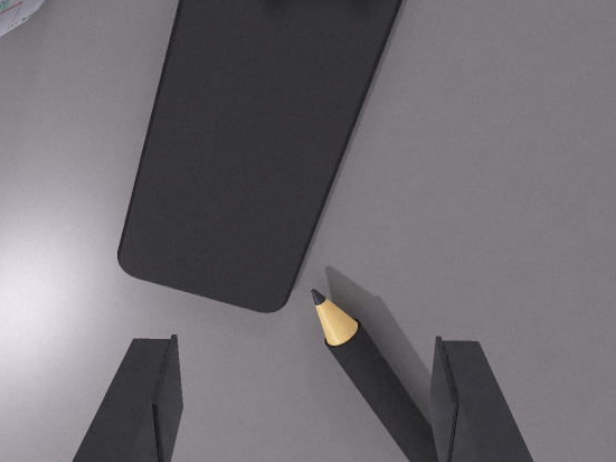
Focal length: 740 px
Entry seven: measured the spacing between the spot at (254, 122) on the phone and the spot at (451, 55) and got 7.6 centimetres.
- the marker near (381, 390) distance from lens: 31.9 centimetres
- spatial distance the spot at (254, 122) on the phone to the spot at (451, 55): 7.6 centimetres
